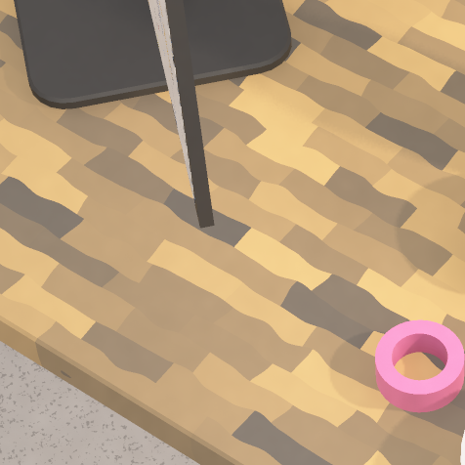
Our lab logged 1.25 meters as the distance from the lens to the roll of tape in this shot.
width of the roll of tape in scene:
0.05 meters.
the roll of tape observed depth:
1.25 meters.
